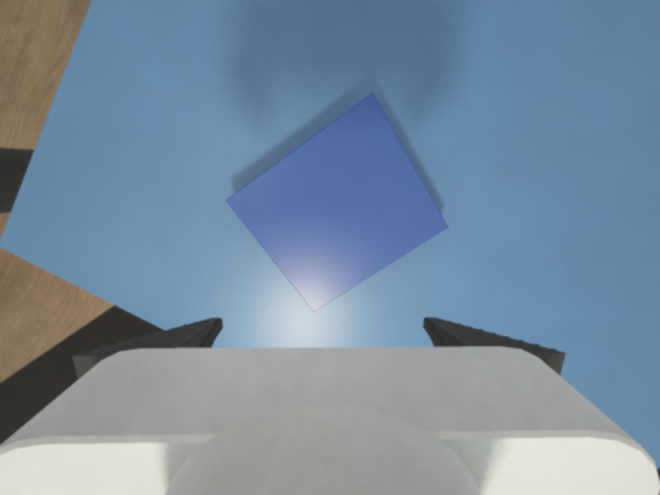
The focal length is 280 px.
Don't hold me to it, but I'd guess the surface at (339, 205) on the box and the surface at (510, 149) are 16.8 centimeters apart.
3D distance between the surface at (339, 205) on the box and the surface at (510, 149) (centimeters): 17
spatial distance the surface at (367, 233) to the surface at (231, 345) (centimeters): 19.6
